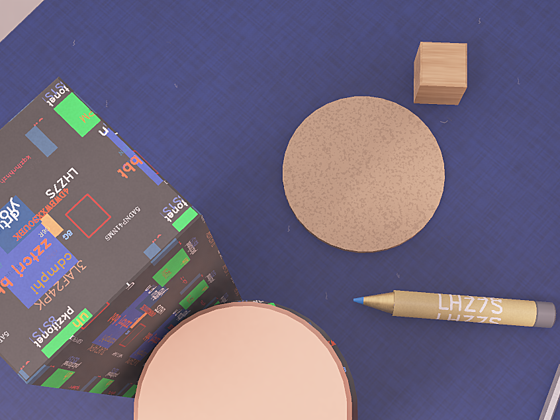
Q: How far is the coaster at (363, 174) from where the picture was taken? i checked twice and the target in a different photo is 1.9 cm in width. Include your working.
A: Real size ≈ 9.4 cm
Endpoints: (282, 174), (444, 174)
Size in the image = 444 - 282 = 162 px
Focal length ≈ 740 px
Distance from the camera = focal length · real size / size in the image = 740 · 9.4 / 162 = 42.9 cm
